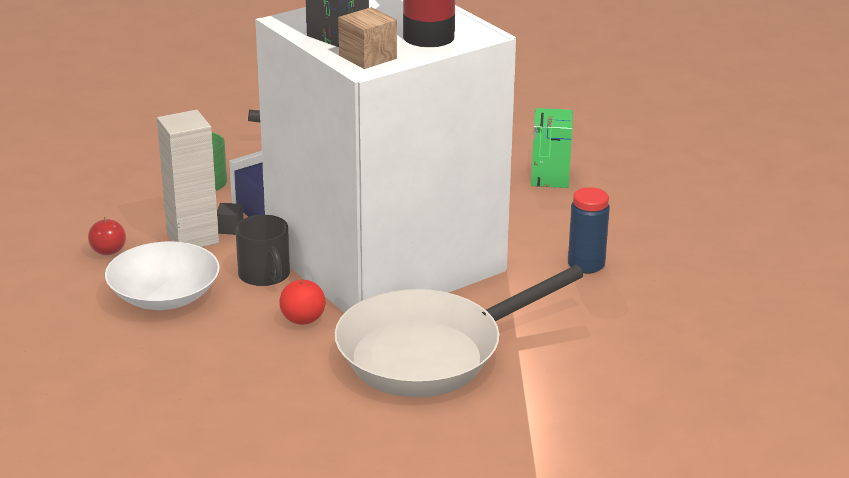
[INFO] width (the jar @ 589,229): 0.06 meters
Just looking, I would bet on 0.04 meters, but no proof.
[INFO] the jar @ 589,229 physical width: 0.06 meters
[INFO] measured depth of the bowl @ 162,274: 2.49 meters
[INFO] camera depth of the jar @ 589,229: 2.47 meters
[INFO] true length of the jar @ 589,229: 0.14 meters
